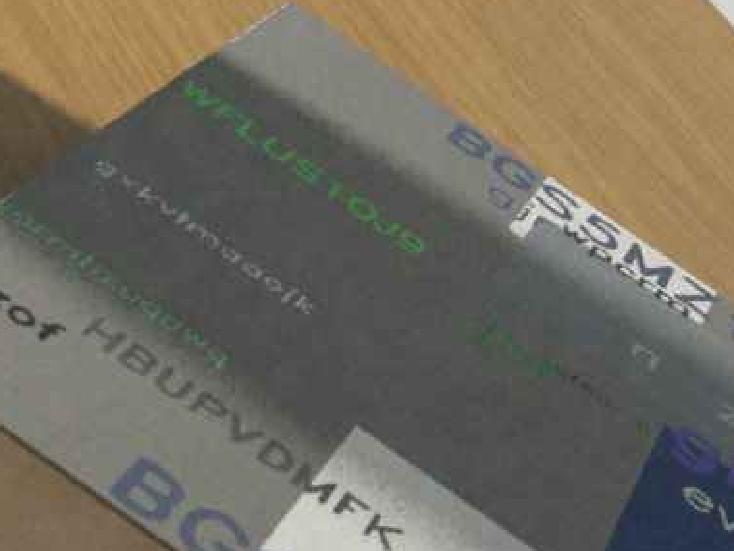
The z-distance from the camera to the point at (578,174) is 0.56 m.
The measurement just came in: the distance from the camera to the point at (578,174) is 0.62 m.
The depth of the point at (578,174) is 0.62 m.
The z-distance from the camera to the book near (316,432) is 0.39 m.
